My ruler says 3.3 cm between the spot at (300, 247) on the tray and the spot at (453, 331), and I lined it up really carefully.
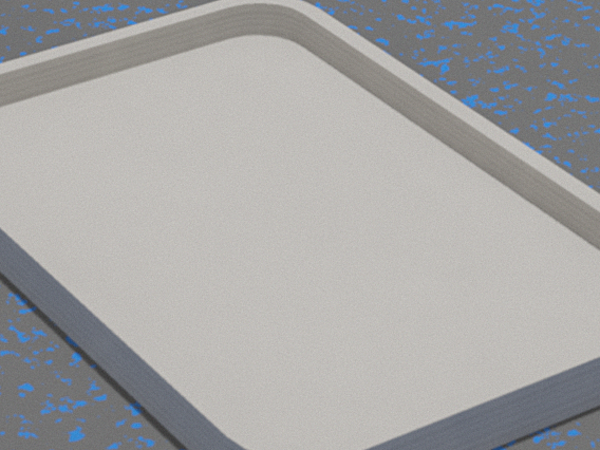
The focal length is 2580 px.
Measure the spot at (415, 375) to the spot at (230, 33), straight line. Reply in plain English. From the spot at (415, 375) to the spot at (230, 33) it is 11.2 cm.
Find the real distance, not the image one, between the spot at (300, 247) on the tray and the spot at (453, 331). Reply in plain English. In the real scene, the spot at (300, 247) on the tray and the spot at (453, 331) are separated by 3.3 cm, point to point.
